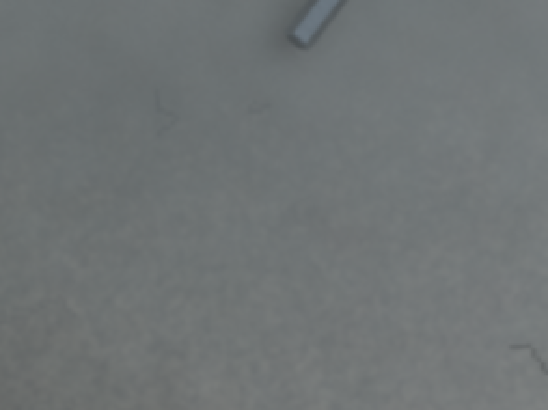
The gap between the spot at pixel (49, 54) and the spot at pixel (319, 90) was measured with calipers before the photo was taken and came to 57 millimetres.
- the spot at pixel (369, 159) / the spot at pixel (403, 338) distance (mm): 39
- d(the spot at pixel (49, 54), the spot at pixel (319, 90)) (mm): 57
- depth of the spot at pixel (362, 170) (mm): 262
